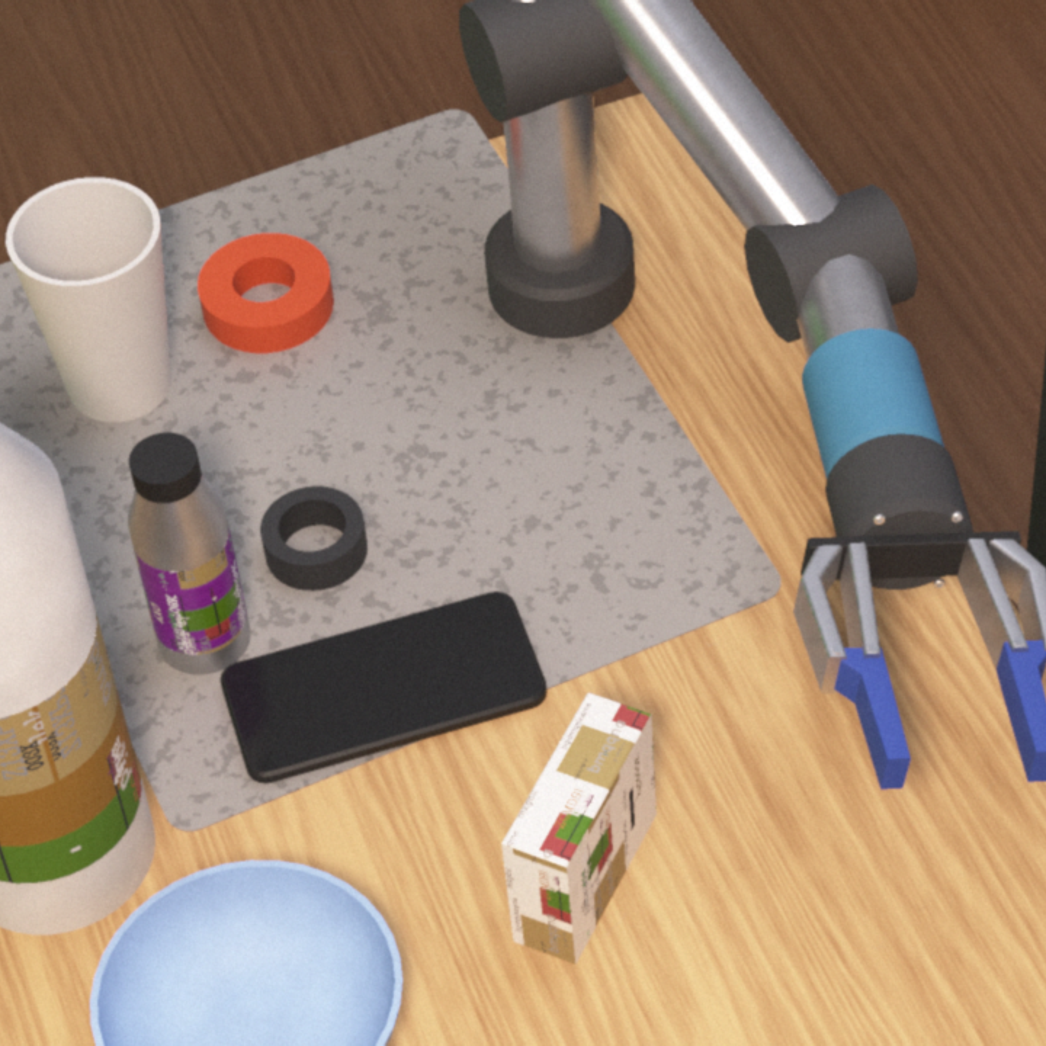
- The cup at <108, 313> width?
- About 0.06 m
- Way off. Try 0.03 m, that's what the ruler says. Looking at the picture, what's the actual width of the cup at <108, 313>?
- 0.03 m
